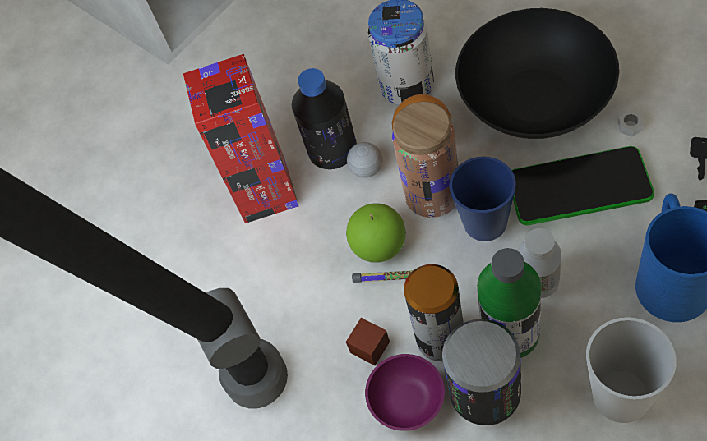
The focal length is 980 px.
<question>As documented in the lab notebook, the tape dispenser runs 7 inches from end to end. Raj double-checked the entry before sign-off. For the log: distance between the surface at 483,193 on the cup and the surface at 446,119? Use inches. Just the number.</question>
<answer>5.1</answer>
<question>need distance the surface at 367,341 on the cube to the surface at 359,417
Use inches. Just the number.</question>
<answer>3.2</answer>
